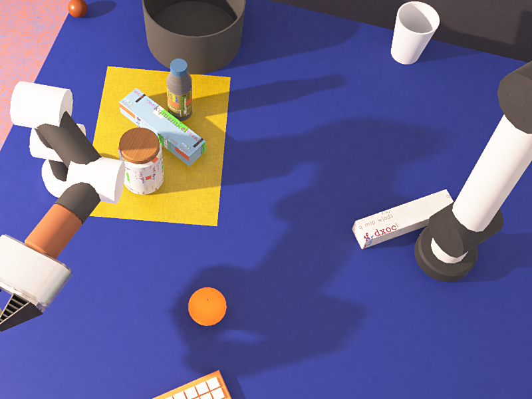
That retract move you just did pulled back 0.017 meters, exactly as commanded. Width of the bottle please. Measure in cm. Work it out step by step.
Depth ≈ 137.1 cm
Edges: (167, 89), (191, 89)
Size in the image = 191 − 167 = 24 px
Focal length ≈ 750 px
Actual size = depth × size in the image / focal length = 137.1 × 24 / 750 = 4.4 cm
